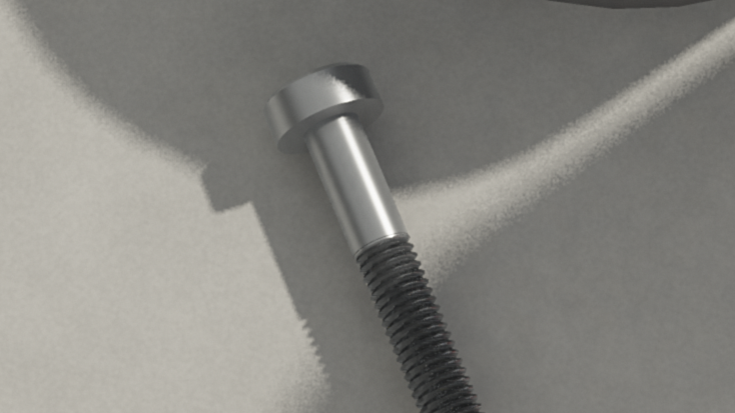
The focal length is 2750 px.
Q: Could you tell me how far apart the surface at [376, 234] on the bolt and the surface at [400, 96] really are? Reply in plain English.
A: The Euclidean distance from the surface at [376, 234] on the bolt to the surface at [400, 96] measures 26 mm.
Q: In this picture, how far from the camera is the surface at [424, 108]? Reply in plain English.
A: Measured from the camera, the surface at [424, 108] is 372 mm away.
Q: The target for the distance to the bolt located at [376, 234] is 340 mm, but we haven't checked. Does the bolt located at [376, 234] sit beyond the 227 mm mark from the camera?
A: Yes.
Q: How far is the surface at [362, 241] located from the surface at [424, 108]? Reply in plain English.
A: The segment joining the surface at [362, 241] and the surface at [424, 108] has a length of 26 mm.
